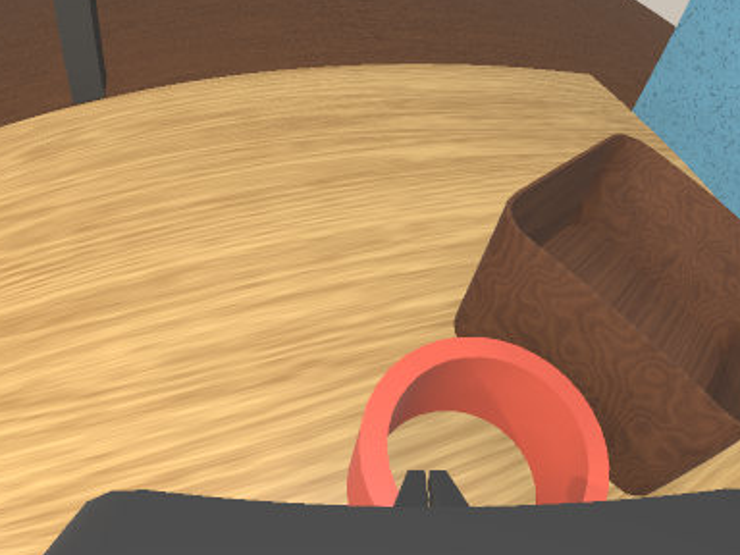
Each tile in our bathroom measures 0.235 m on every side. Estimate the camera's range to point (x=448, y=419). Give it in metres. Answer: 0.221
